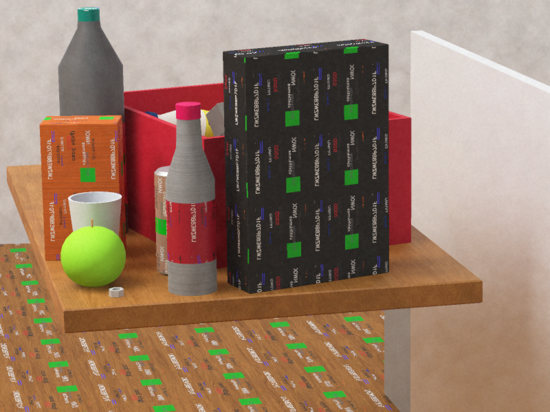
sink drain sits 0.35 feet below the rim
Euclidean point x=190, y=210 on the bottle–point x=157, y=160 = 0.9 feet.
